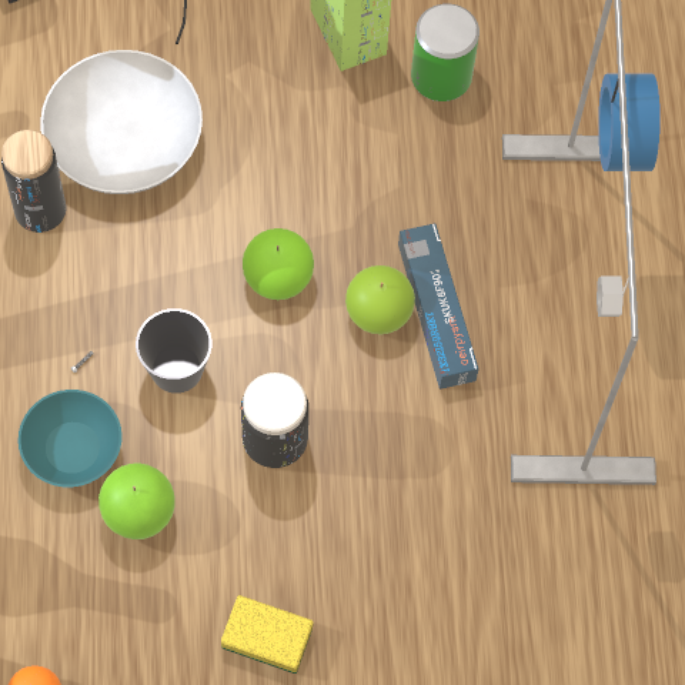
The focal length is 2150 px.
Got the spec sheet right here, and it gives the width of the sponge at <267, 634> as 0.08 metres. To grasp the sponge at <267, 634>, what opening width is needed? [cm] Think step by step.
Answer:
Real size ≈ 8.0 cm (your figure)
There's nothing to calculate: the width is 8.0 cm.
